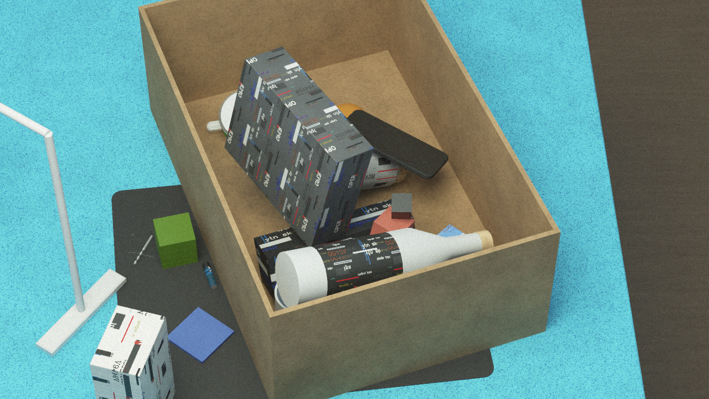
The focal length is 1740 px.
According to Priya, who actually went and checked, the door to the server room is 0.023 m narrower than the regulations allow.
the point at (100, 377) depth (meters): 2.2
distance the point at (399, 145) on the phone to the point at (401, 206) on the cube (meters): 0.2
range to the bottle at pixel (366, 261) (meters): 2.3
